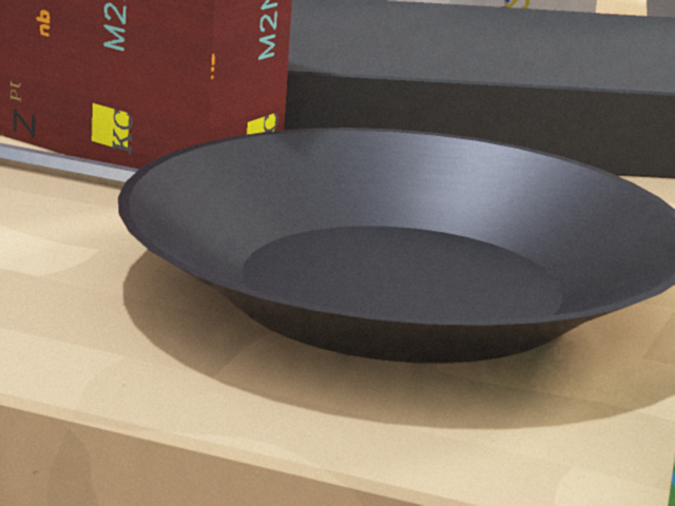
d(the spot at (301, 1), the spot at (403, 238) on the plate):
18 cm.
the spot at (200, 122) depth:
60 cm.
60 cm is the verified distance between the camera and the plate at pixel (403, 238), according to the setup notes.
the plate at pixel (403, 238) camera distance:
60 cm.
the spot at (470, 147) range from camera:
63 cm.
